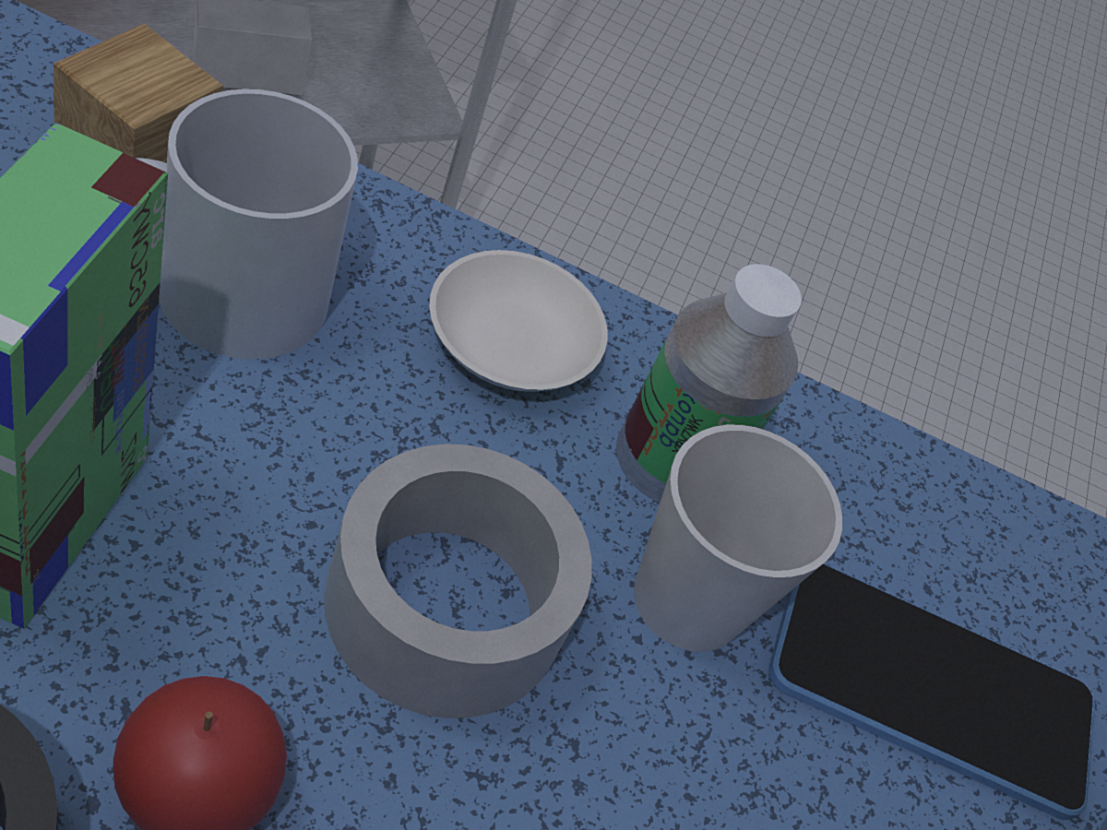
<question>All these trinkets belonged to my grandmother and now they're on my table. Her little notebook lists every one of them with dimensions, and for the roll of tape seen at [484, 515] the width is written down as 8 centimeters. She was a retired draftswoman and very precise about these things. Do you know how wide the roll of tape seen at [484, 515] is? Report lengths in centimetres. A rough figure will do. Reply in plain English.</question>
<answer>The physical width of the roll of tape seen at [484, 515] comes out to 8 centimeters.</answer>
